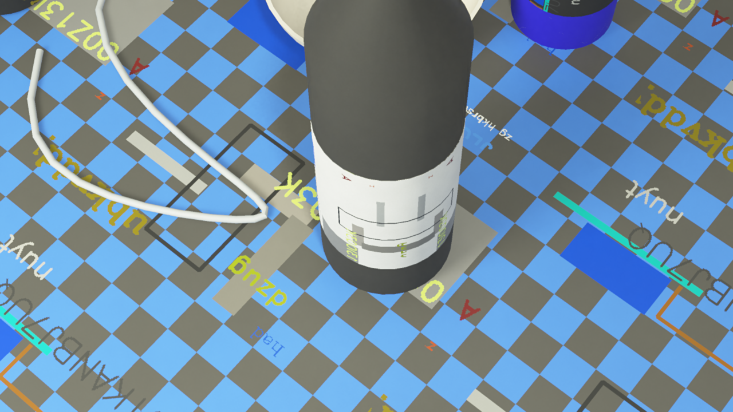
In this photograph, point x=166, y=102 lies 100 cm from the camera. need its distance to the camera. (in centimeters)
100 cm
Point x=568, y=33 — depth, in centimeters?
100 cm
